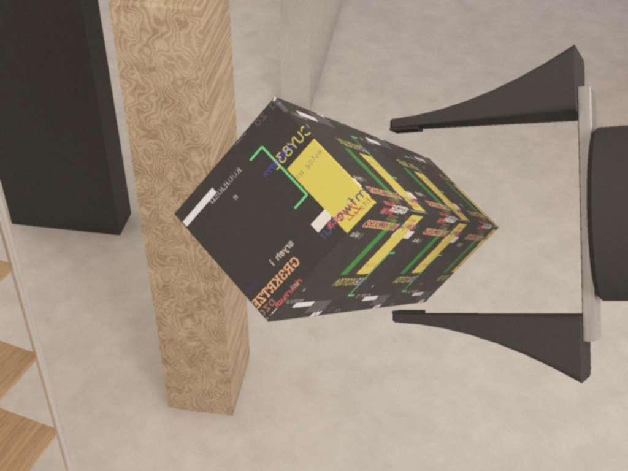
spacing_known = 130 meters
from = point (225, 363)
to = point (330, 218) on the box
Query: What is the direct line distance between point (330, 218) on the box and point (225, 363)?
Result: About 1.318 meters, going by the photo. Is 130 meters a typo?
